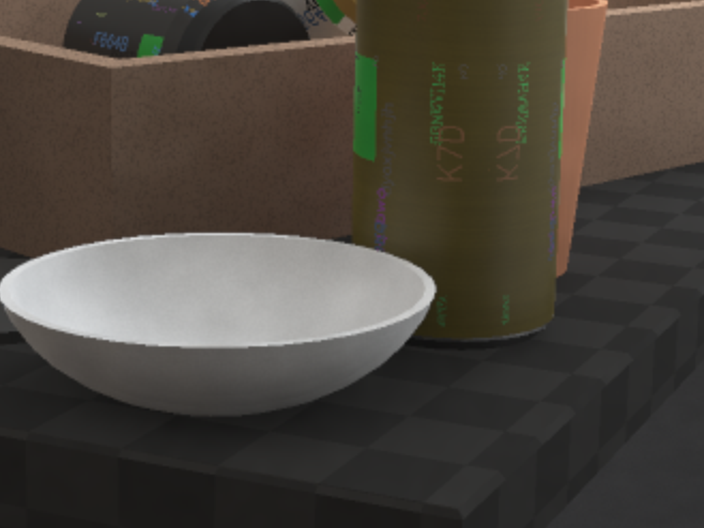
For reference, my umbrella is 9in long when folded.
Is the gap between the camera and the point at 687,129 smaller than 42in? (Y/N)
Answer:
Y.
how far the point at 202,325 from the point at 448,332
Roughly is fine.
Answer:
Approx. 3in.
